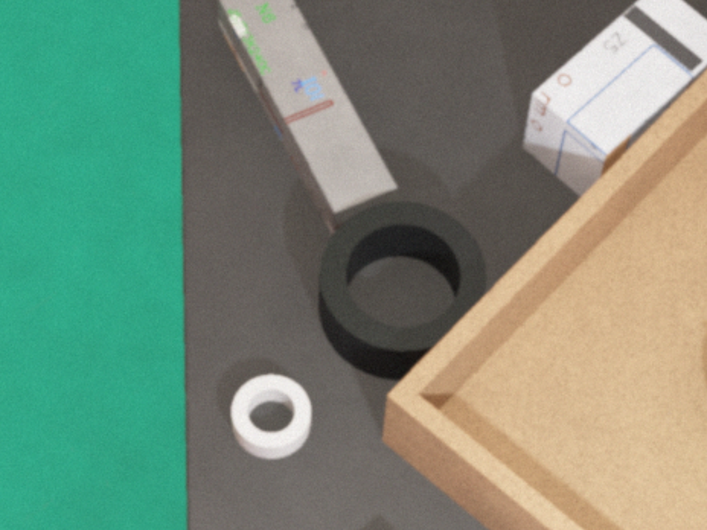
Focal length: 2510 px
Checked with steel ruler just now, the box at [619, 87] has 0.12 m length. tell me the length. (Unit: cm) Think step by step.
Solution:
True size ≈ 12.0 cm (your figure)
So the length is 12.0 cm.
